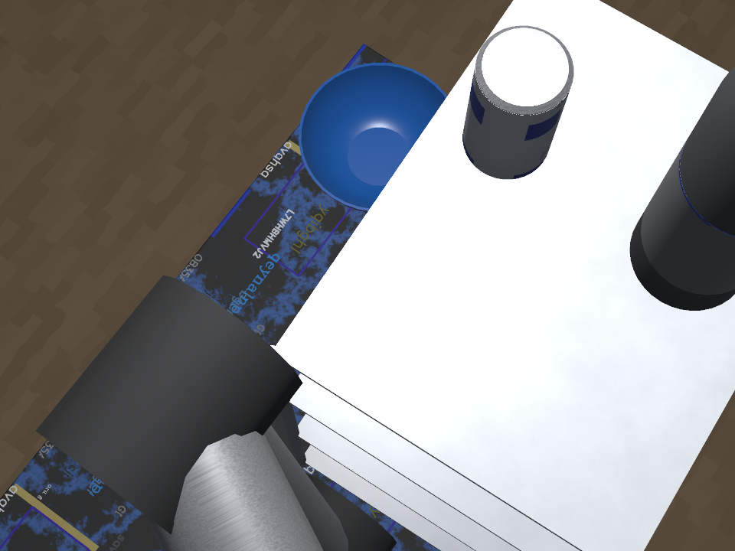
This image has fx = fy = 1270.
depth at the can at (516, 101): 0.836 m
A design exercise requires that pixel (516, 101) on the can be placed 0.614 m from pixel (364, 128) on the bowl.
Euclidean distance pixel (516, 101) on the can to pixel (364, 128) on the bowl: 0.638 m
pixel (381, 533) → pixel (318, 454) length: 0.253 m
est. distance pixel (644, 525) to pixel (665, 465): 0.045 m
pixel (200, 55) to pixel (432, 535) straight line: 1.387 m
